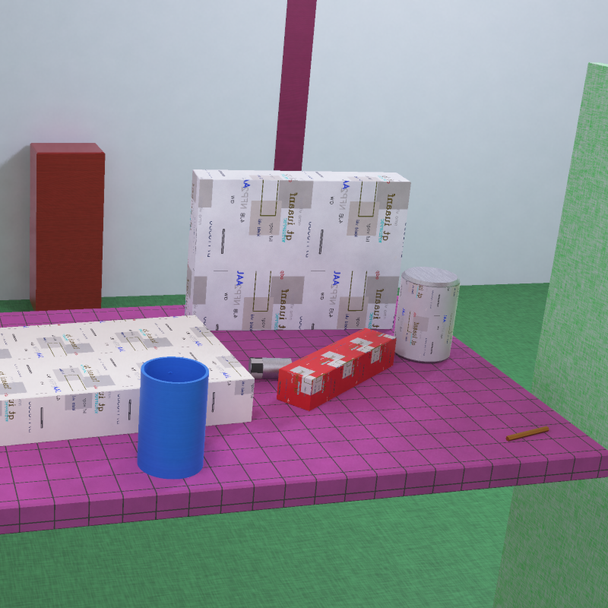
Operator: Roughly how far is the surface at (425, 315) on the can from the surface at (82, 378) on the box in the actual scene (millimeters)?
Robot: 467 mm
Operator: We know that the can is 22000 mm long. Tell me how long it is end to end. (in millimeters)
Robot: That 22000 mm doesn't fit this picture. I'd estimate 124 mm.
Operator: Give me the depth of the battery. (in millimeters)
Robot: 1285 mm
